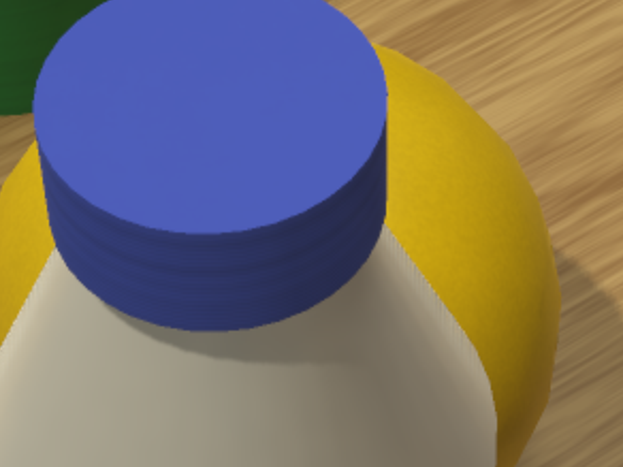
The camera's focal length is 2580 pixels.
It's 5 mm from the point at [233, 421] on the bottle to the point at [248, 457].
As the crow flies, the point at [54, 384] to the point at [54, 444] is 7 mm.
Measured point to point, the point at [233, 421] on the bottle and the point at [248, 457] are 5 mm apart.
